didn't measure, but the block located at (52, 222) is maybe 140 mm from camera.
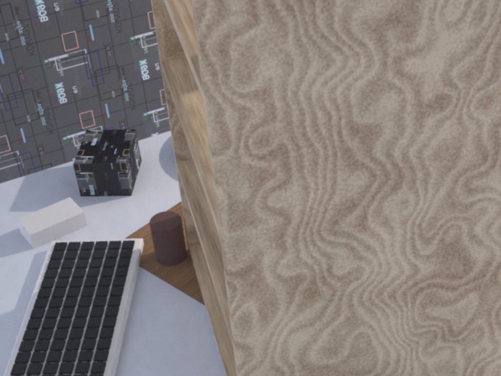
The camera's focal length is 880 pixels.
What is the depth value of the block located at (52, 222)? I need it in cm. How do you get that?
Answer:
Physical size ≈ 8.8 cm
Edge pixels: (22, 234), (81, 209)
Size in pixels = √((81 - 22)² + (234 - 209)²) = 64 px
Distance = focal length · physical size / size in pixels = 880 · 8.8 / 64 = 121.0 cm
